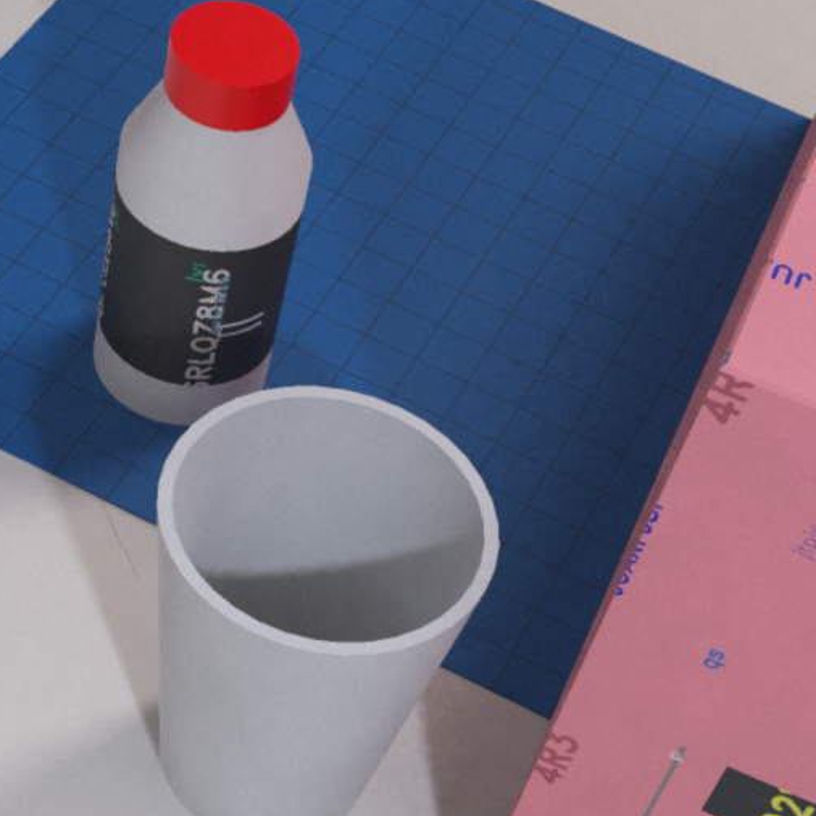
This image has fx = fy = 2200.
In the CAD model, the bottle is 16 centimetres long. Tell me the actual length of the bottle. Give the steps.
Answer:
Physical size ≈ 16.0 cm (from the question)
Answer: 16.0 cm
